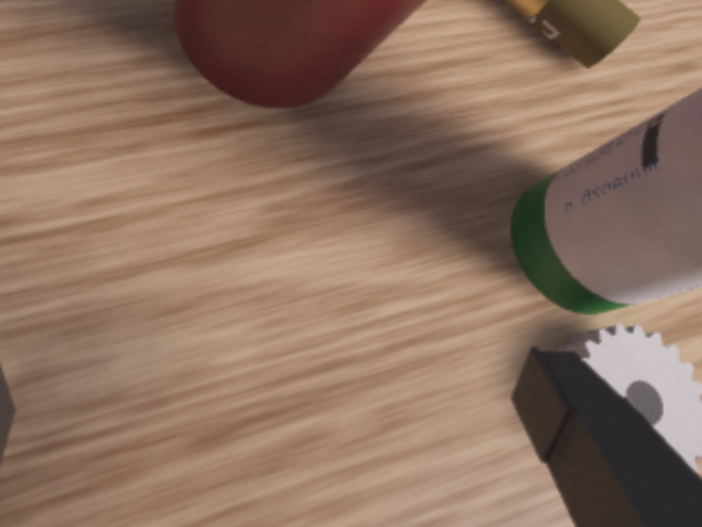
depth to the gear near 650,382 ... 20 cm
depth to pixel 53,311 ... 15 cm
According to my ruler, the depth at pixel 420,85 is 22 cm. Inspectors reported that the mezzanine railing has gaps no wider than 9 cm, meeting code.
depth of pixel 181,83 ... 18 cm
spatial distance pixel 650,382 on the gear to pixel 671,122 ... 8 cm
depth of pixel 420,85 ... 22 cm
